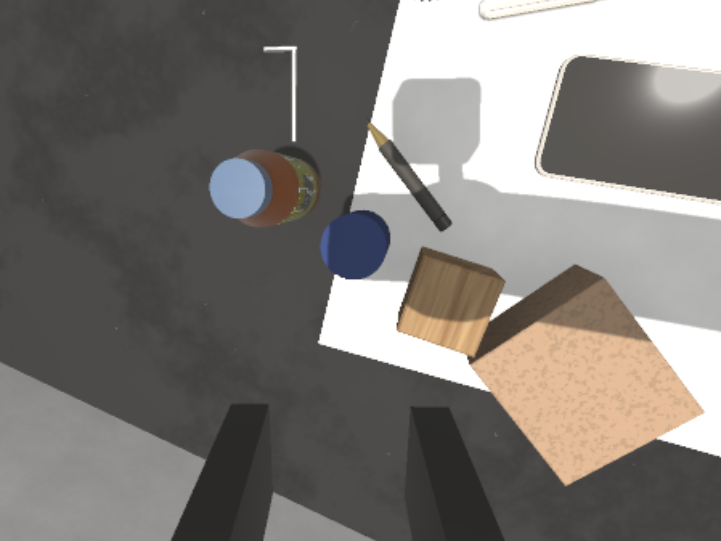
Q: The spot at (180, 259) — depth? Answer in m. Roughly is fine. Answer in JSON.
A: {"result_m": 0.37}
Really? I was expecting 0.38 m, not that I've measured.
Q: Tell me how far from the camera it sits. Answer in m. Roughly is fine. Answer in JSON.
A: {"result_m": 0.37}
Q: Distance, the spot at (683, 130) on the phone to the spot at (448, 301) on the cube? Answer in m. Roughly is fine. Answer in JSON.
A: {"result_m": 0.18}
